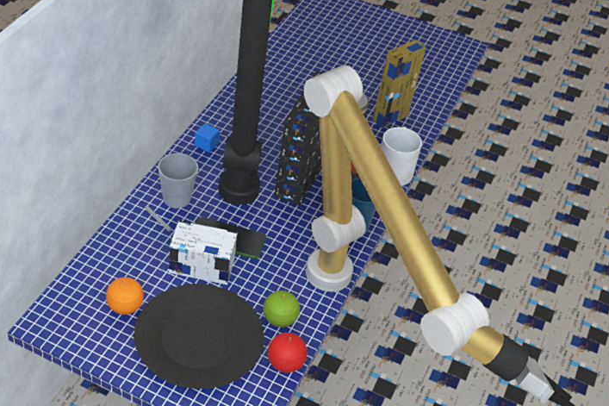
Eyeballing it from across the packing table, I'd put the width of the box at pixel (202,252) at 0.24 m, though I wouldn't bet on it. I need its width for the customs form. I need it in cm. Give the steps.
Distance: about 177.8 cm
Edges: (169, 246), (234, 258)
Span in the image = sqrt((234 - 169)^2 + (258 - 246)^2) = 66 px
Focal length: about 950 px
True span = distance * span in the image / focal length = 177.8 * 66 / 950 = 12.4 cm
